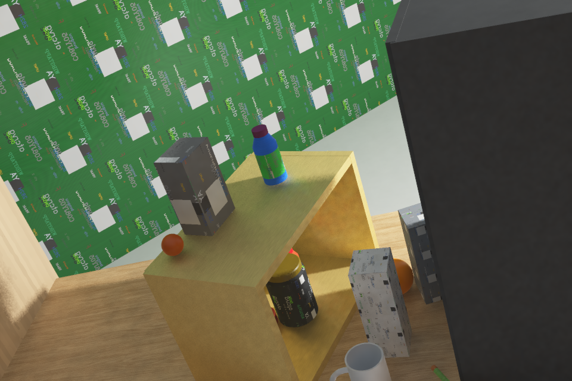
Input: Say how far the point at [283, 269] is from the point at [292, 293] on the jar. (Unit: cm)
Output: 5 cm
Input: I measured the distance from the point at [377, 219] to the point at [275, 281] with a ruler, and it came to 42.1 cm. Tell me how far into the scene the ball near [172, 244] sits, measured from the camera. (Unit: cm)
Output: 122.1 cm
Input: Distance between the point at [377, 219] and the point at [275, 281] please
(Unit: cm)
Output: 42.1 cm
